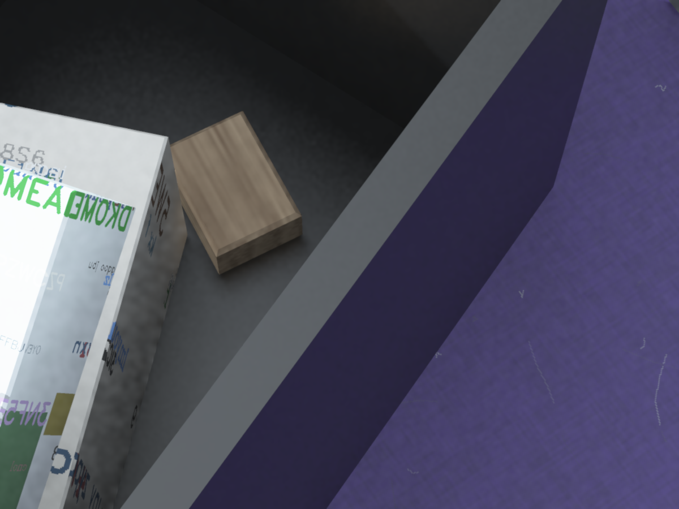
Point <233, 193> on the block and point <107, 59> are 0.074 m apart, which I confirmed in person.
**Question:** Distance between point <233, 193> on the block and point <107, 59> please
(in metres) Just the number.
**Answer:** 0.074

